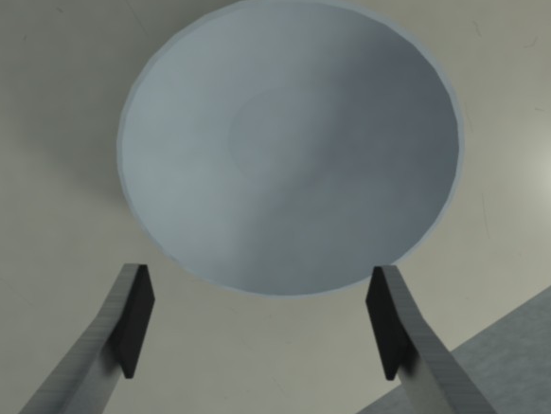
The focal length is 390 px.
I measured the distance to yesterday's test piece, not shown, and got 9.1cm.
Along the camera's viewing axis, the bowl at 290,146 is 26.8cm out.
